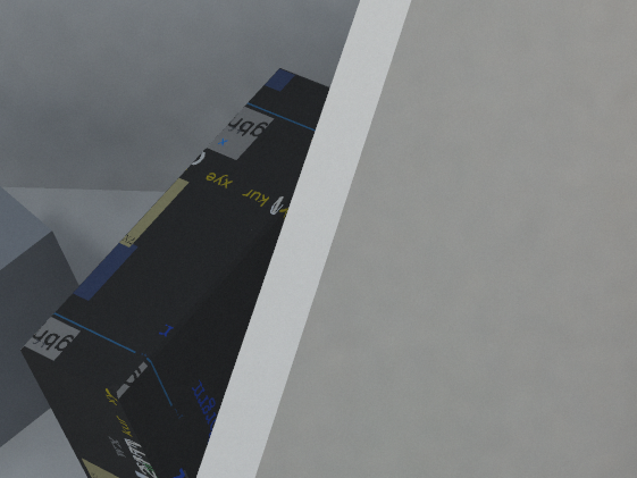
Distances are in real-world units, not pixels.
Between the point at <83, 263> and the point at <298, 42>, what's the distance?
roughly 0.084 meters
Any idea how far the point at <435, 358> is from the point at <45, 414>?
roughly 0.262 meters
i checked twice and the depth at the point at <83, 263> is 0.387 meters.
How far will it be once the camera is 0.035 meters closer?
0.352 meters
